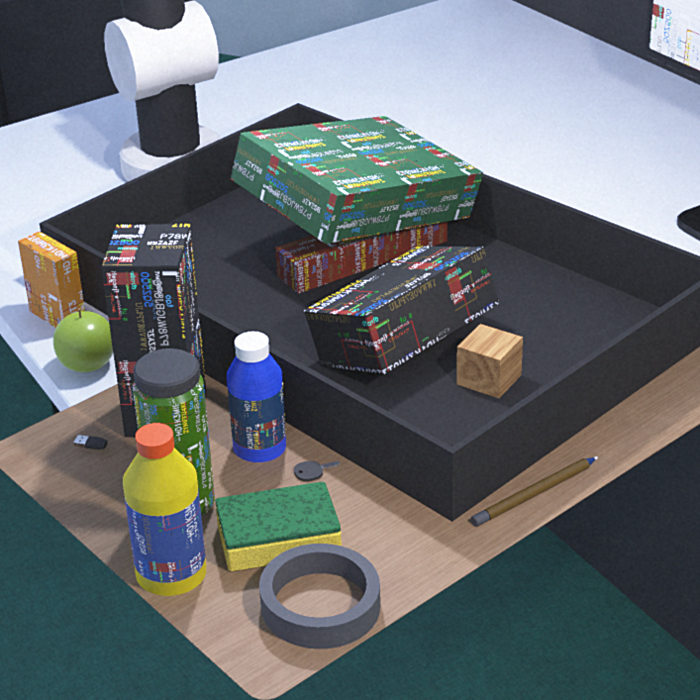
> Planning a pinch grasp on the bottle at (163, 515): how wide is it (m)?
0.059 meters wide.
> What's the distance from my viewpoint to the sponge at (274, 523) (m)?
It's about 1.257 meters away.
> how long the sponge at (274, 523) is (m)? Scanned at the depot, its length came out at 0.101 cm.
I think there's been a mix-up: it looks like 0.101 meters, not 0.101 cm.
